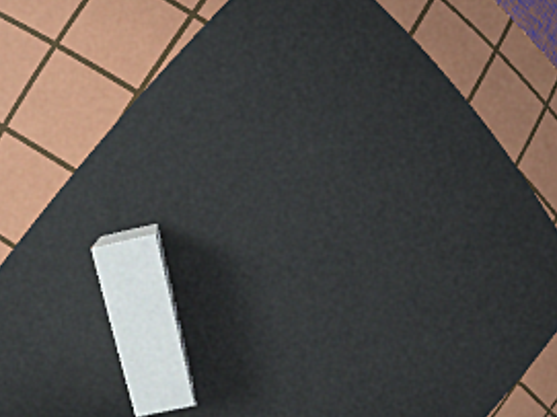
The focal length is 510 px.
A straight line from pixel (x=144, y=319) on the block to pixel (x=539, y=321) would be 260 millimeters long.
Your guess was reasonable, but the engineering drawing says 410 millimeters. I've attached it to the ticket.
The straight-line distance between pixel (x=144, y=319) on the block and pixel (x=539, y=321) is 410 millimeters.
